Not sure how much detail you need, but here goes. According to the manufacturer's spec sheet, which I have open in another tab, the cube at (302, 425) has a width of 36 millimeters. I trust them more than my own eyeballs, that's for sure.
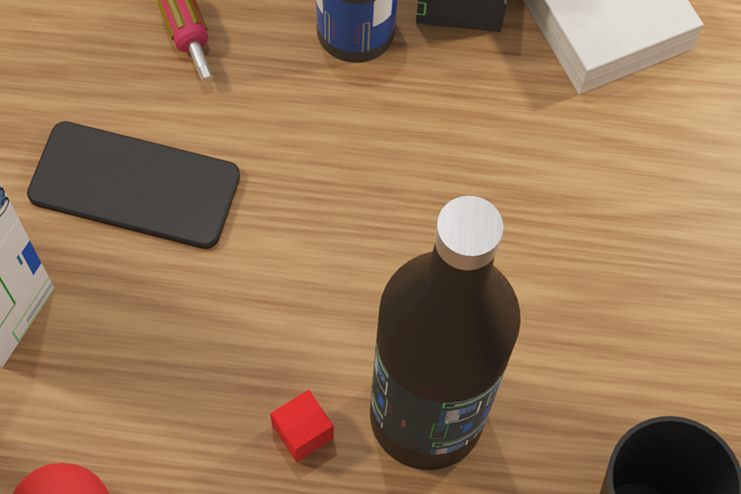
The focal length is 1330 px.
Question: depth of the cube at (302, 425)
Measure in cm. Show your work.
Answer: Actual span ≈ 3.6 cm (as stated)
Edges: (281, 439), (324, 411)
Span in pixels = √((324 − 281)² + (439 − 411)²) = 51 px
Distance = focal length × actual span ÷ span in pixels = 1330 × 3.6 ÷ 51 = 93.9 cm
